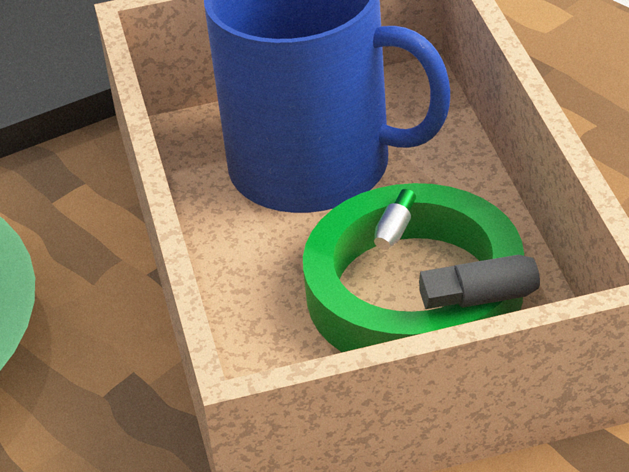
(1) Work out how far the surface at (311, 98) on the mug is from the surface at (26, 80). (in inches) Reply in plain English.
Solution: Around 9 inches, point to point.
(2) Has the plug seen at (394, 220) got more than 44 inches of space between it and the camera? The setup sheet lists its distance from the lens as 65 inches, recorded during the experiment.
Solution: Yes.
